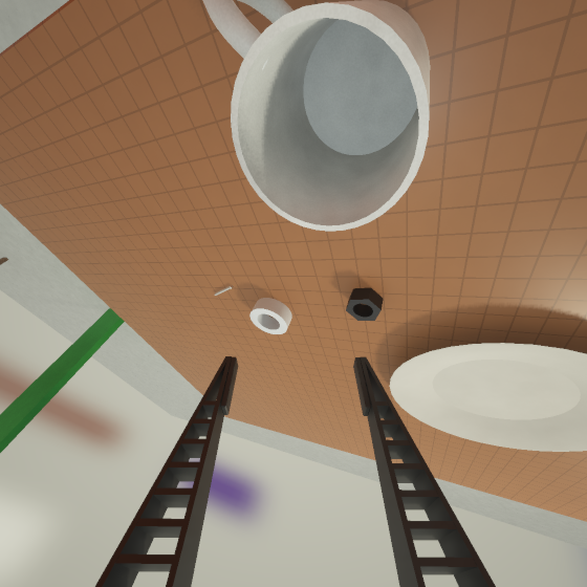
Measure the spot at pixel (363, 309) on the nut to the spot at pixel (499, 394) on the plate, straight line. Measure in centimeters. 20.4
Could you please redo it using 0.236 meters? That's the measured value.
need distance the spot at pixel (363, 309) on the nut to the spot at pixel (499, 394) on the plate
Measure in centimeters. 23.6
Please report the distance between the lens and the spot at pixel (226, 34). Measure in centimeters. 11.5
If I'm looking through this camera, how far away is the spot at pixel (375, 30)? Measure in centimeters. 9
